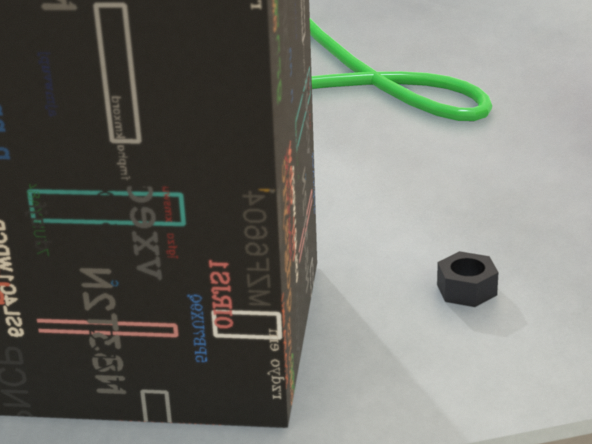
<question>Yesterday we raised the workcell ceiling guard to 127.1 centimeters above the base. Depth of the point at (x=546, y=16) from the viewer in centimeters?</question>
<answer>45.3 centimeters</answer>
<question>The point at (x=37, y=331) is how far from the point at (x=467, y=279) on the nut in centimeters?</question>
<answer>10.1 centimeters</answer>
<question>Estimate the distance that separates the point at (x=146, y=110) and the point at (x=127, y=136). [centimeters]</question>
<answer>0.7 centimeters</answer>
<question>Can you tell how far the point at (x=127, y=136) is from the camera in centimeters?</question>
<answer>22.5 centimeters</answer>
